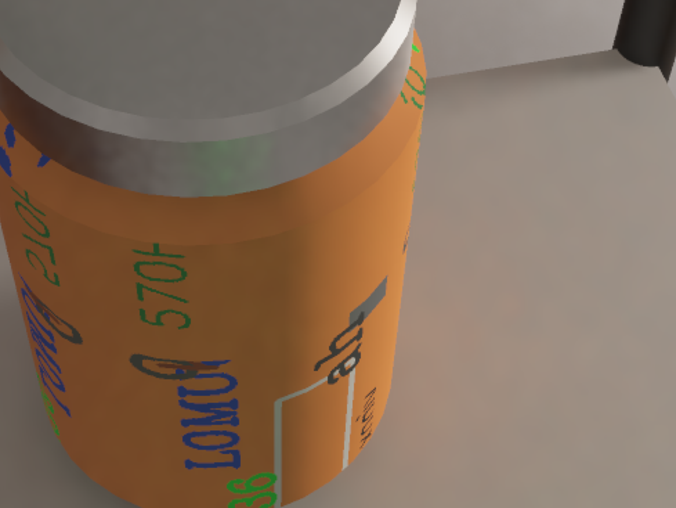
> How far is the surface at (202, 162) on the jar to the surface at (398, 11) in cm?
~3.5cm
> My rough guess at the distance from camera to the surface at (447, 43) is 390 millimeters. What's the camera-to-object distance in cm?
~92cm
